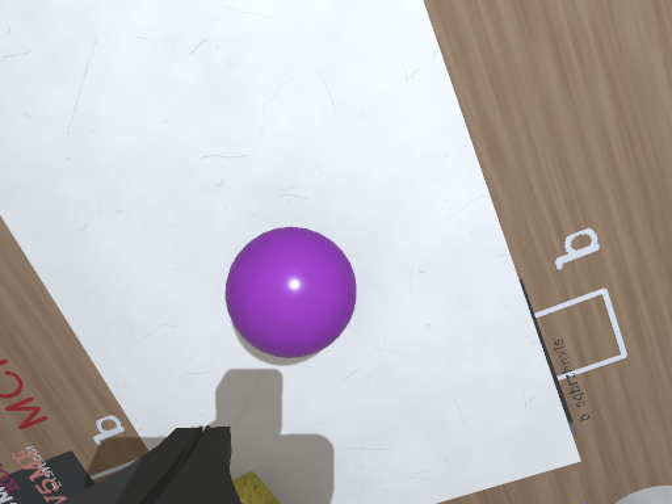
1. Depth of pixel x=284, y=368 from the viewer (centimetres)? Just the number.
26
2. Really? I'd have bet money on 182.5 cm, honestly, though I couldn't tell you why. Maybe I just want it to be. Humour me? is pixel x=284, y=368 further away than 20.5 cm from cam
Yes.
